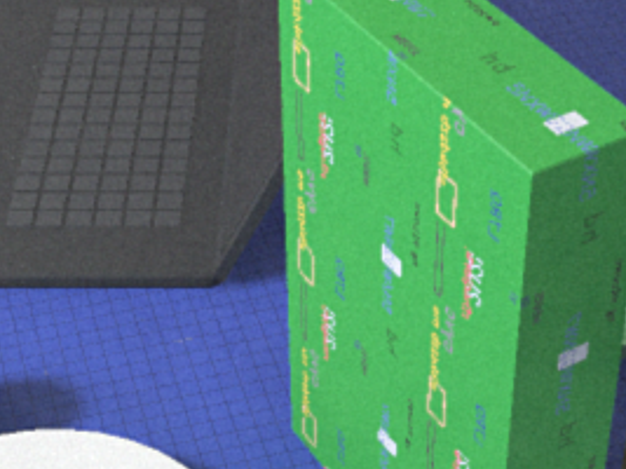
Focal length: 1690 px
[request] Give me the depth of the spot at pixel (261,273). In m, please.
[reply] Around 1.057 metres
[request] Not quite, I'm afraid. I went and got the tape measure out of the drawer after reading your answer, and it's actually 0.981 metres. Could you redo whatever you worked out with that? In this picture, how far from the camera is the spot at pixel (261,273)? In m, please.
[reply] 0.981 metres
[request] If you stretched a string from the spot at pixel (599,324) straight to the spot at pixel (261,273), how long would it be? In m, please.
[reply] Around 0.351 metres
